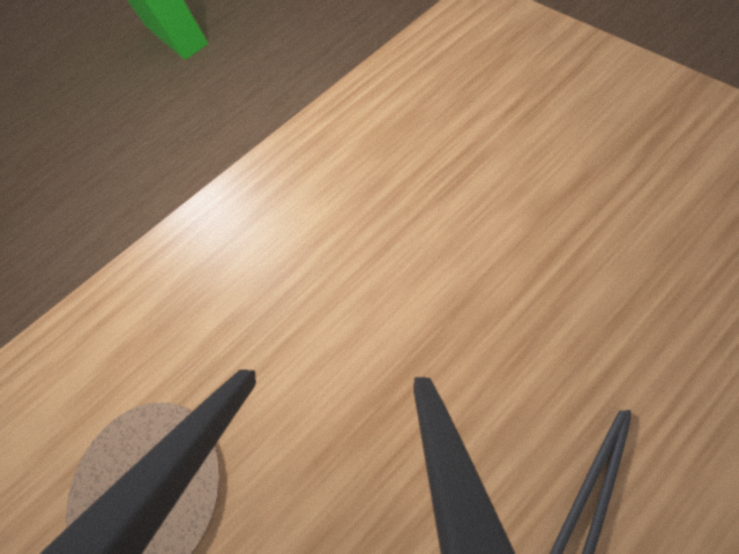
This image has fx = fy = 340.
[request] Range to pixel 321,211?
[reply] around 24.6 centimeters
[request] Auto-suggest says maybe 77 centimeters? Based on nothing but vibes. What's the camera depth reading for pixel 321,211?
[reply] around 24.6 centimeters
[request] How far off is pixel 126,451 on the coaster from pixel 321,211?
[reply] around 19.1 centimeters
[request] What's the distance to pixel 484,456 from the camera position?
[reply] around 17.8 centimeters
